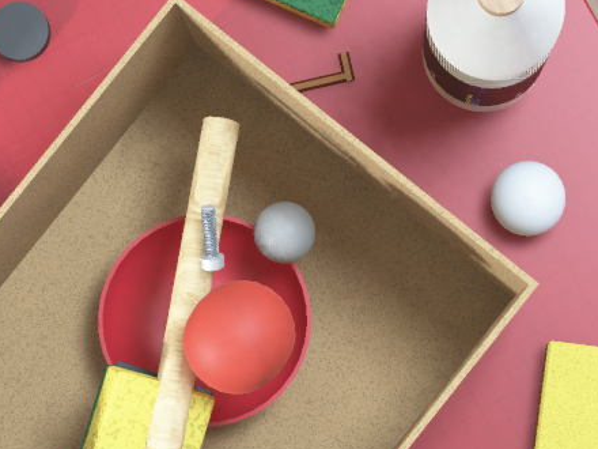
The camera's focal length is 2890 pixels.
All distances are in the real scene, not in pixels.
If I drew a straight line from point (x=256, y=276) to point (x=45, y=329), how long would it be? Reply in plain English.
I get 0.16 m.
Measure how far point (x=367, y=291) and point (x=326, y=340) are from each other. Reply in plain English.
Around 0.05 m, point to point.
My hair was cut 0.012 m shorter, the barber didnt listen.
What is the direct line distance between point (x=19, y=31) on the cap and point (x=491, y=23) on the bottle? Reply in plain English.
Around 0.42 m, point to point.
